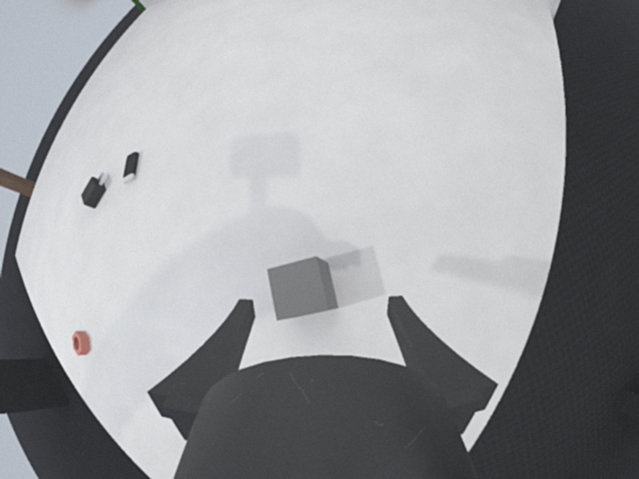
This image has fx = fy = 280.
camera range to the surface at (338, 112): 25.2 cm.
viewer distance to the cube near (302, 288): 18.6 cm.
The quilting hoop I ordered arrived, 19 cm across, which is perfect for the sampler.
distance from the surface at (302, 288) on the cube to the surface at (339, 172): 11.1 cm.
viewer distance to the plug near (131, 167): 30.7 cm.
